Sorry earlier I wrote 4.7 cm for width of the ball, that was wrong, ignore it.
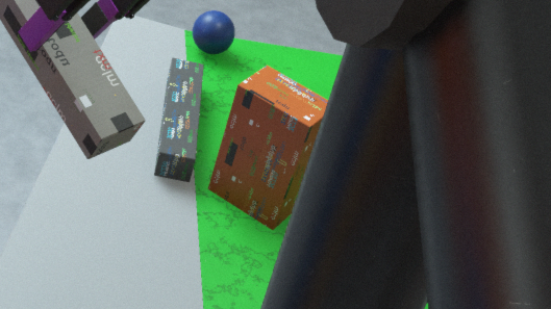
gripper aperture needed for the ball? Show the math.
Distance ~ 127.9 cm
Edges: (193, 32), (234, 32)
Size in the image = 234 - 193 = 41 px
Focal length ~ 940 px
Physical size = distance * size in the image / focal length = 127.9 * 41 / 940 = 5.6 cm
